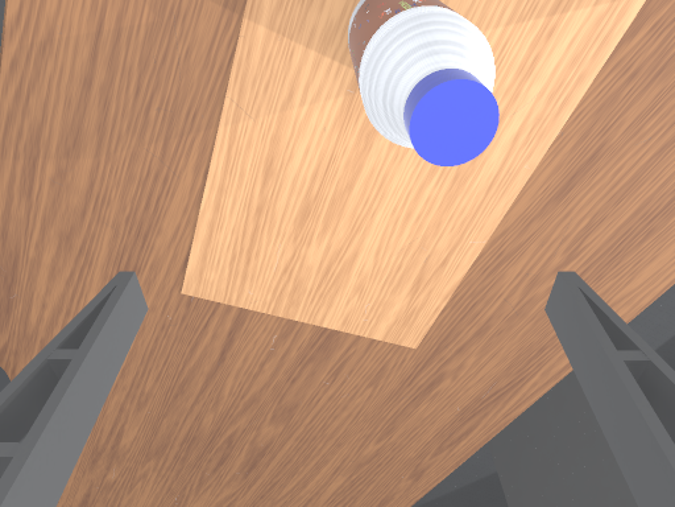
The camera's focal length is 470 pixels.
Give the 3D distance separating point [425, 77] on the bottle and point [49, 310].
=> 14.8 in
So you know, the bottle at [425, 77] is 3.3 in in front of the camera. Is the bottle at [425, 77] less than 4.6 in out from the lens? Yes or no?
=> yes
